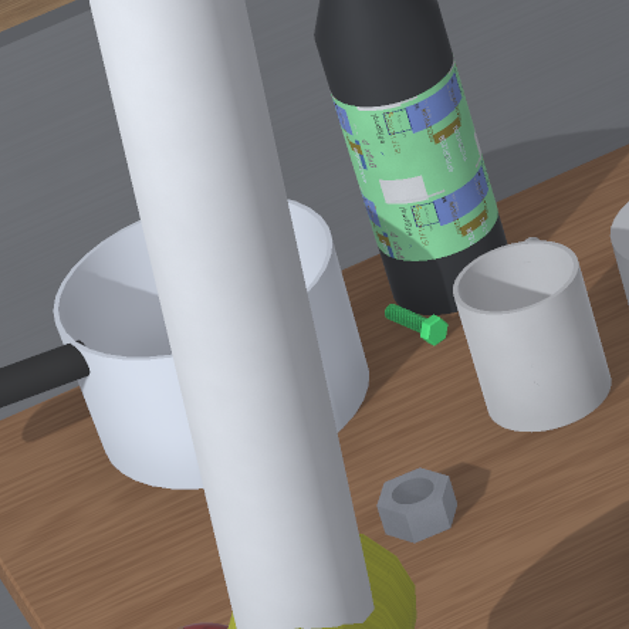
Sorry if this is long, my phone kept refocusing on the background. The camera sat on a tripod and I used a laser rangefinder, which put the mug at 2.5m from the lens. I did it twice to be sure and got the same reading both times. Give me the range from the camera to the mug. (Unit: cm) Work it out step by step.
Distance = 250.0 cm (from the question)
No estimate is needed, so the answer is 250.0 cm.
